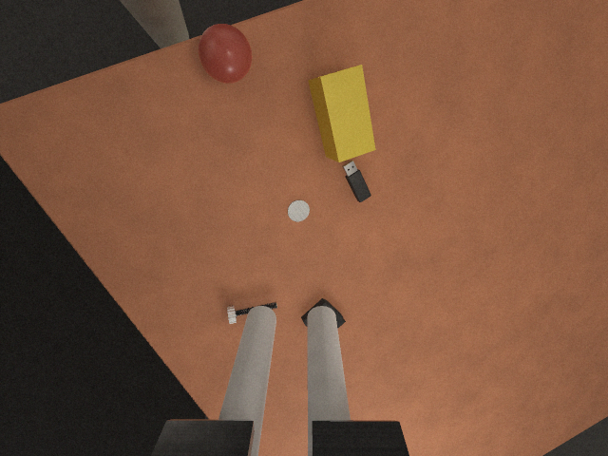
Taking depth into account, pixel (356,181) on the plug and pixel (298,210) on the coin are 0.067m apart.
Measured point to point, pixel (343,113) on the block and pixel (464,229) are 0.239m apart.
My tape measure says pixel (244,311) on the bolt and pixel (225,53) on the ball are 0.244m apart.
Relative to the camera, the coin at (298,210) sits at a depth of 0.317m.
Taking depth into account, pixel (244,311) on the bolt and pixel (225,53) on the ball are 0.244m apart.
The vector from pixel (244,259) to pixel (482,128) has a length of 0.304m.
